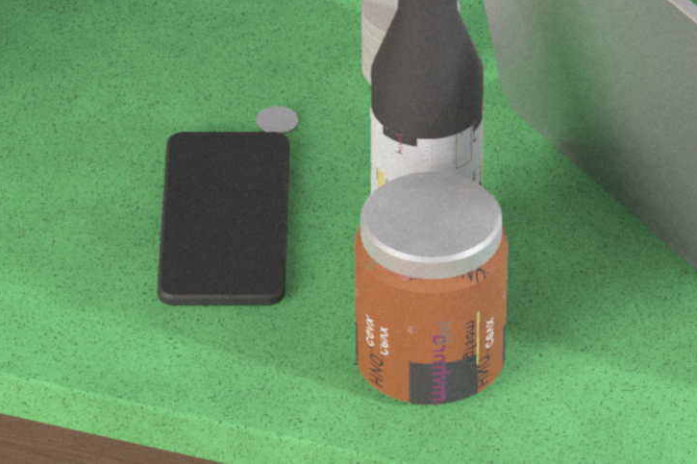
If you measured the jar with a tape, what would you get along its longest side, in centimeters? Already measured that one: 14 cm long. 14 cm
